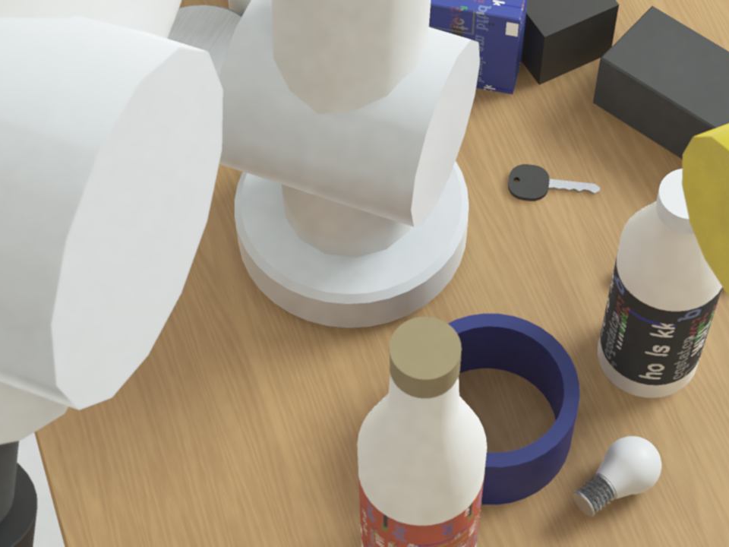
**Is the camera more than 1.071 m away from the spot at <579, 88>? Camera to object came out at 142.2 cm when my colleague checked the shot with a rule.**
yes

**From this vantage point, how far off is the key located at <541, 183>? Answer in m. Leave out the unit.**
1.366

